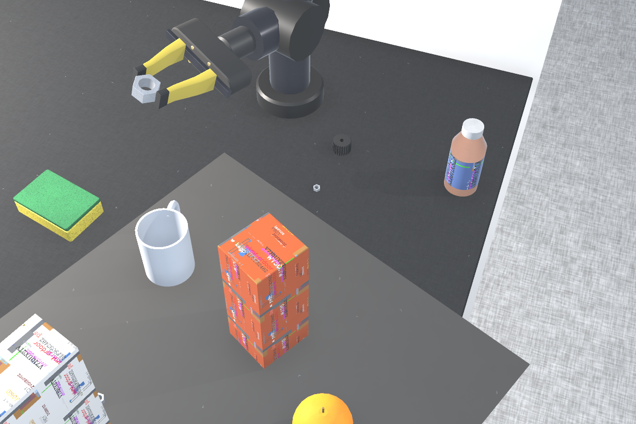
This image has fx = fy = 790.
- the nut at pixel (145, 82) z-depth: 102.2 centimeters.
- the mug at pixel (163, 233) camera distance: 109.8 centimeters.
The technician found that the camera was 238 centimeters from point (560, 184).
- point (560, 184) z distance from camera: 238 centimeters.
